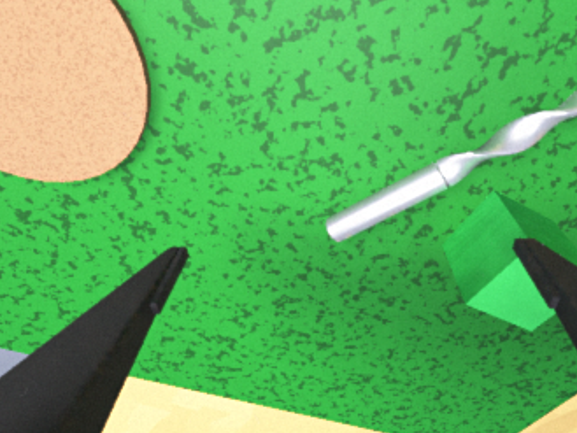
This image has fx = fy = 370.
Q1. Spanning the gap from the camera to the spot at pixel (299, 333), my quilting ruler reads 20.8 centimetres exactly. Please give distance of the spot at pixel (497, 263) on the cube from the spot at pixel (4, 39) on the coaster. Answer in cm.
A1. 18

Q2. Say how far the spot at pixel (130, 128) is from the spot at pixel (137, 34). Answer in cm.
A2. 3.3

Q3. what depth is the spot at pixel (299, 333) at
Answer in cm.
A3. 20.8

